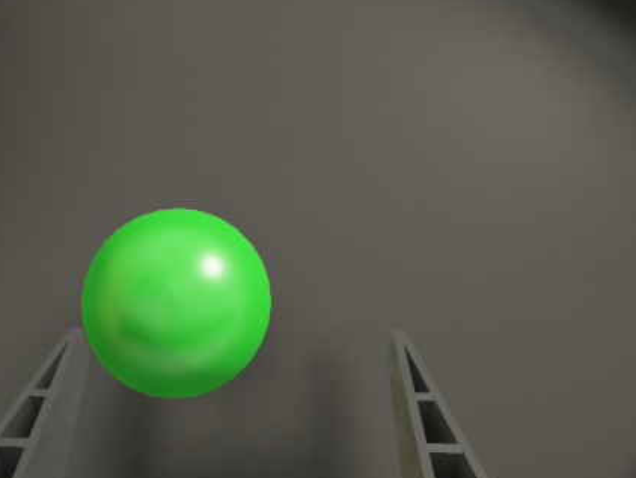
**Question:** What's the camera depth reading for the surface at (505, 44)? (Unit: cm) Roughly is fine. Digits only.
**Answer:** 23

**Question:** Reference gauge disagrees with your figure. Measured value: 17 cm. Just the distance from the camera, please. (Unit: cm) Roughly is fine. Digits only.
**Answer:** 17

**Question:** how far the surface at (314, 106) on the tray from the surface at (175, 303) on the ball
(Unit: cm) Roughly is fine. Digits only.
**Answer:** 7

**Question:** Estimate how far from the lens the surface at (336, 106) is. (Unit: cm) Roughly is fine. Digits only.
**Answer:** 16

